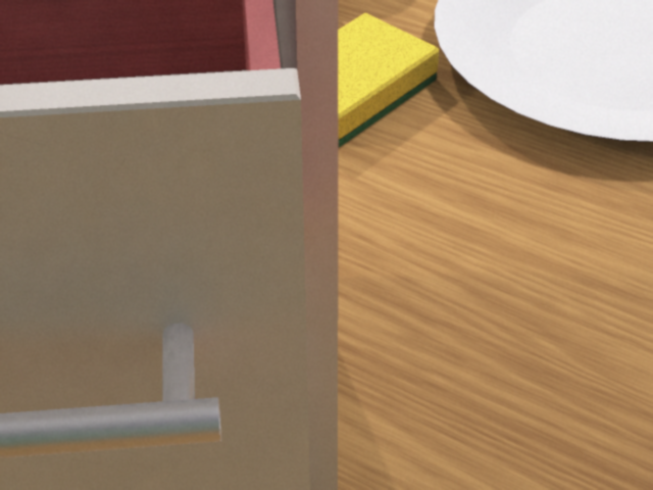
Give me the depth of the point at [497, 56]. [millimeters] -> It's 861 mm away.
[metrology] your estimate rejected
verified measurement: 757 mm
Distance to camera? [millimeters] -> That's 757 mm.
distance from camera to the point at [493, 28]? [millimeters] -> Depth: 780 mm.
